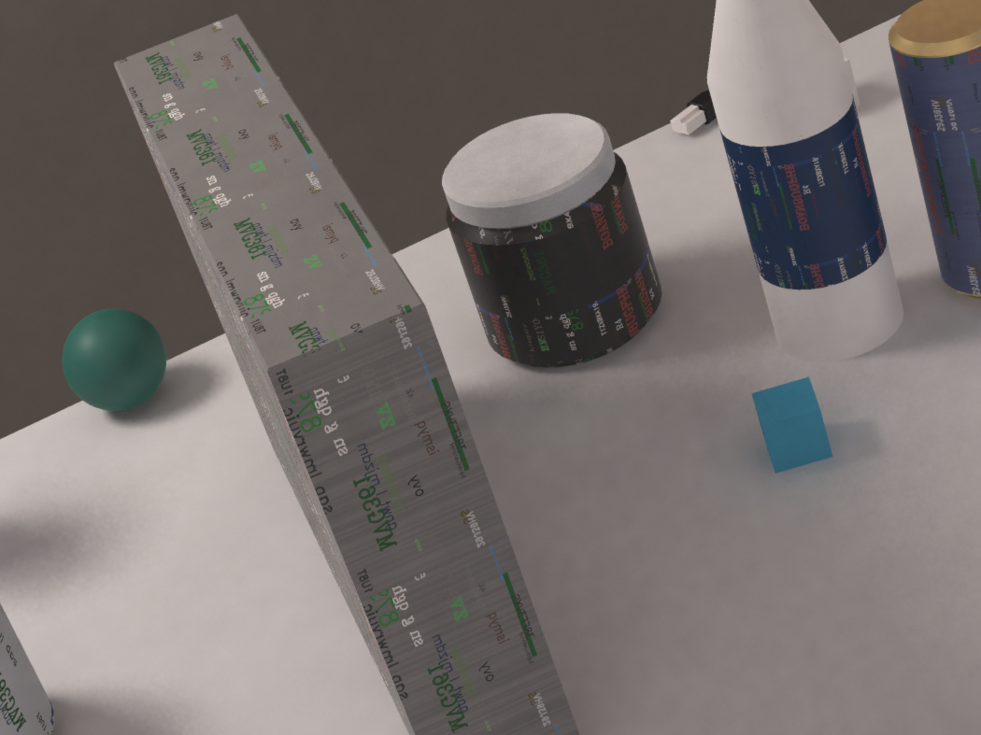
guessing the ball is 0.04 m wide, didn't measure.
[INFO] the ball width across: 0.05 m.
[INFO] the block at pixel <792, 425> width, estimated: 0.026 m.
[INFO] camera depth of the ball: 1.249 m.
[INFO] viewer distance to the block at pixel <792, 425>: 1.091 m.
